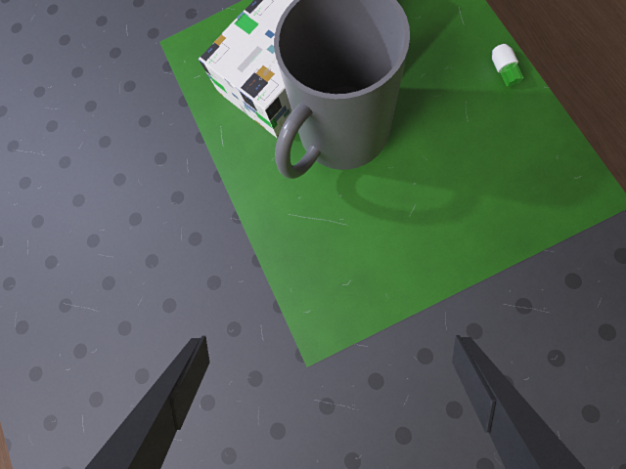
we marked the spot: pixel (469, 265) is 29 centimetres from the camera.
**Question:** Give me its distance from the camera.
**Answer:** The depth is 29 centimetres.

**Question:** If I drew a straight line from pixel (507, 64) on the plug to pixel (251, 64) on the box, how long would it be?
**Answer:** Straight line: 21 centimetres.

